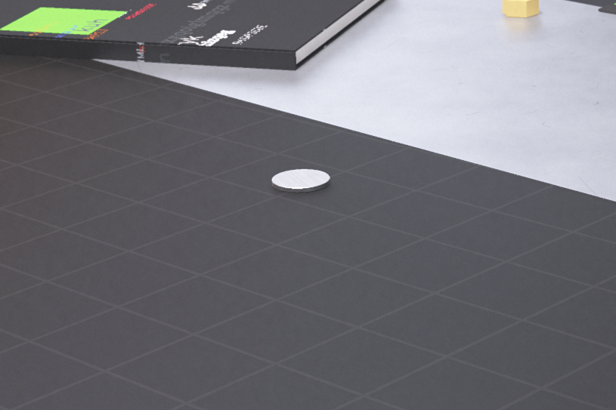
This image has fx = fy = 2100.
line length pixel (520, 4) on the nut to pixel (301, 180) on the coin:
26.5 cm
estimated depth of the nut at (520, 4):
103.2 cm
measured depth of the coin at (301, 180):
80.6 cm
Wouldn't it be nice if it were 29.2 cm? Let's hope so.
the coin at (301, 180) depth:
80.6 cm
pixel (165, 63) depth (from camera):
98.1 cm
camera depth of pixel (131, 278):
72.1 cm
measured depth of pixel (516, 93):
91.2 cm
